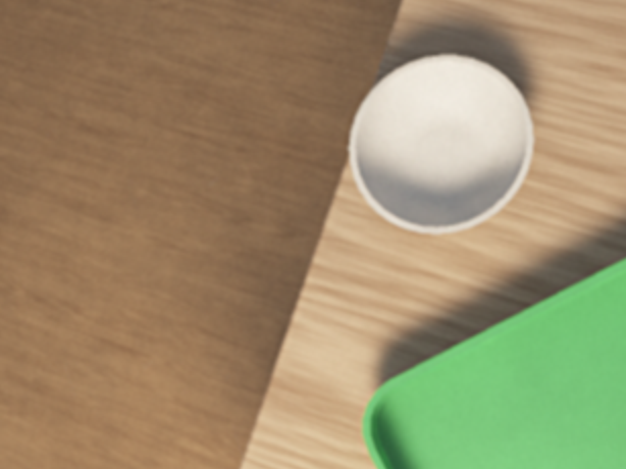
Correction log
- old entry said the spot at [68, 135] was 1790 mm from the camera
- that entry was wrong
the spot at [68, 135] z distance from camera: 1472 mm
